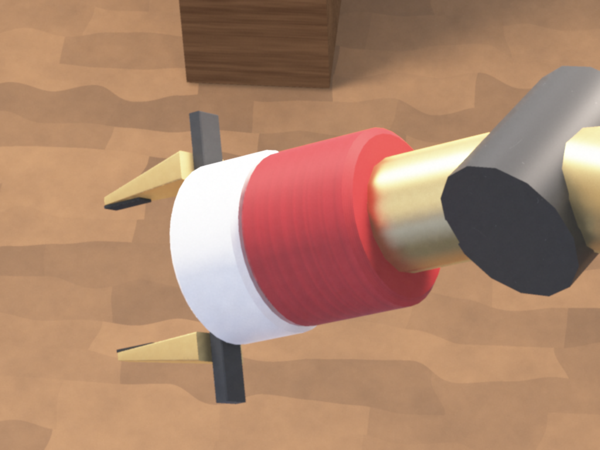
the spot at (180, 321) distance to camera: 244.6 cm
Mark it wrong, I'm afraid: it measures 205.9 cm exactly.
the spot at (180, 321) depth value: 205.9 cm
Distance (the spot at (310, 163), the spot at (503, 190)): 7.8 cm
